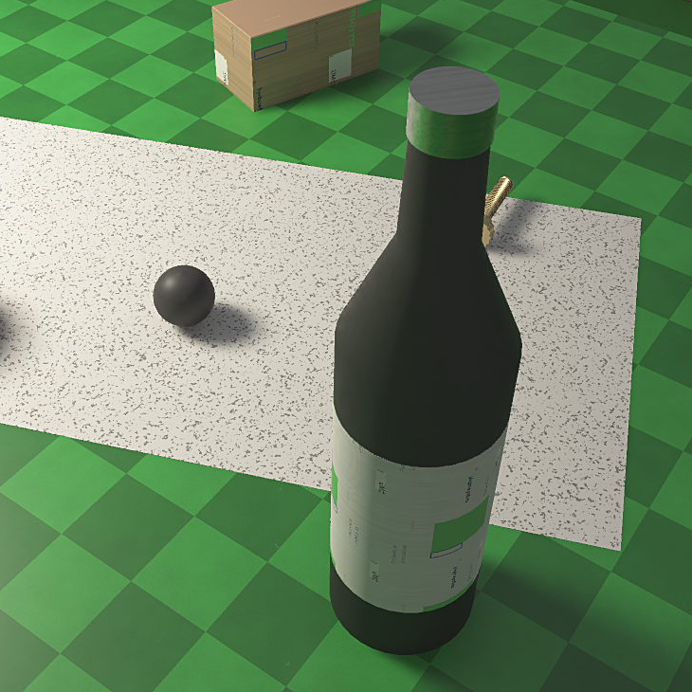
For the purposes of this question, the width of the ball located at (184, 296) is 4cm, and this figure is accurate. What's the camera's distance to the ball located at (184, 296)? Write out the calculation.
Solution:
Real size = 4.0 cm, as given
Opposite edges: (153, 296), (214, 296)
Apparent size = 214 − 153 = 61 px
Focal length ≈ 1060 px
Distance = focal length × real size / apparent size = 1060 × 4.0 / 61 = 69.5 cm
